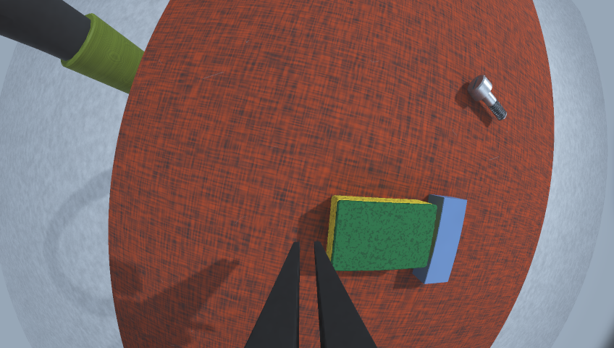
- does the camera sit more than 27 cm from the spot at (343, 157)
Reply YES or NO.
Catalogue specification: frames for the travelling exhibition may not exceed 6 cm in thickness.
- NO
